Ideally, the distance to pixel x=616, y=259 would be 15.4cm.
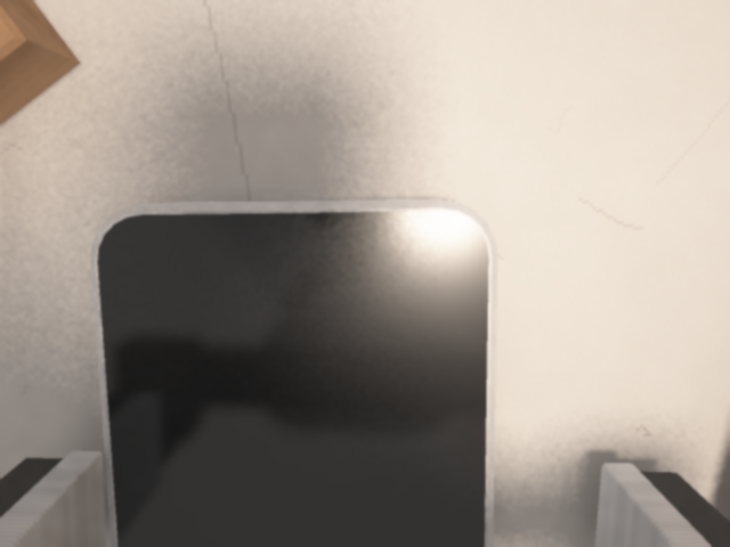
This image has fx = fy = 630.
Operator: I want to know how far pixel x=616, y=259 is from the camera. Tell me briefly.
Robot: 12.7cm or so.
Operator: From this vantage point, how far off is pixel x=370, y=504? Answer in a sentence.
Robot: The depth is 12.5cm.
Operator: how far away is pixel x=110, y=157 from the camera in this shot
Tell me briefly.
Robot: Looks like 12.4cm.
